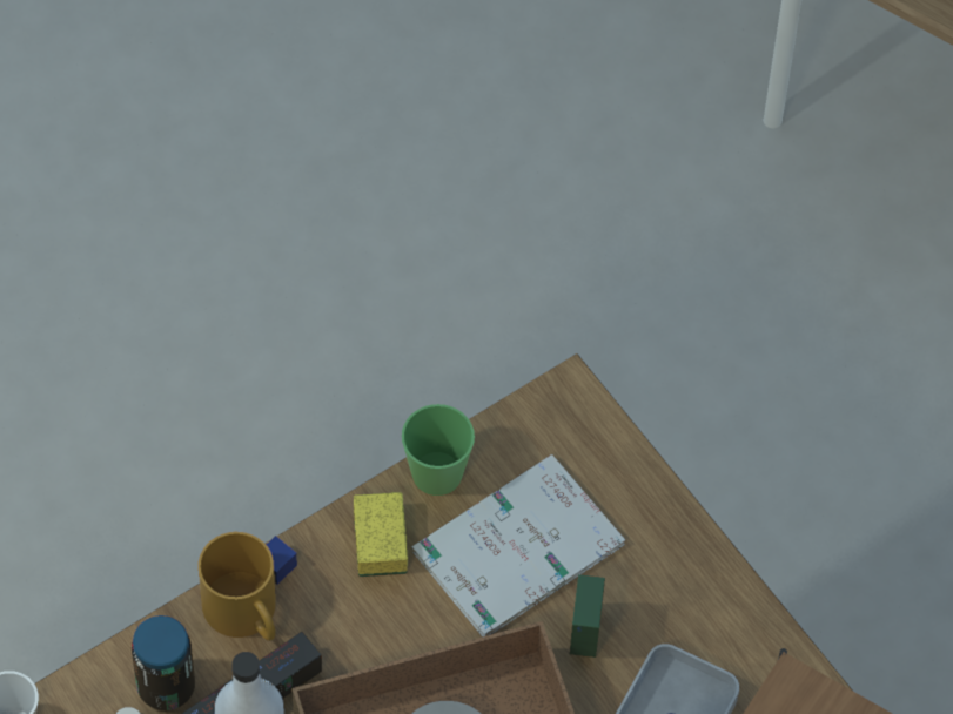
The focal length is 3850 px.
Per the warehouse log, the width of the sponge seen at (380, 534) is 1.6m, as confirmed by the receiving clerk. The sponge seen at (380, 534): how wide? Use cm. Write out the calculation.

1.6m can't be right, so I'll go by the picture.
Depth ≈ 453.6 cm
Edges: (356, 536), (404, 532)
Span in the image = sqrt((404 - 356)^2 + (536 - 532)^2) = 48 px
Actual span = depth * span in the image / focal length = 453.6 * 48 / 3850 = 5.7 cm
